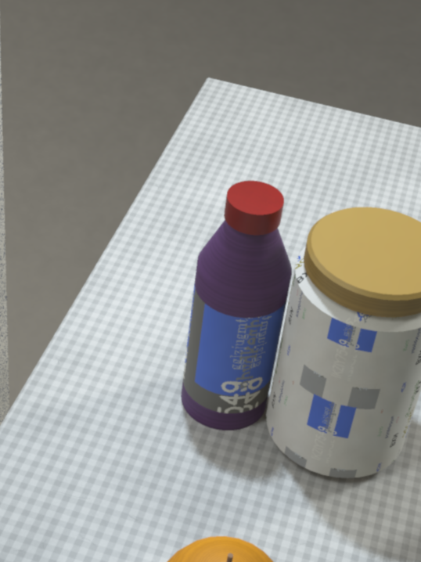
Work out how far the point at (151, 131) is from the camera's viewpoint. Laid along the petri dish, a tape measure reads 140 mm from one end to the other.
2480 mm or so.

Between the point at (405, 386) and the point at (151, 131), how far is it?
About 1945 mm apart.

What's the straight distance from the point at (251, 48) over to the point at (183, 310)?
~2179 mm

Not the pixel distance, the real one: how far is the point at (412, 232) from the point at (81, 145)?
About 1882 mm, straight-line.

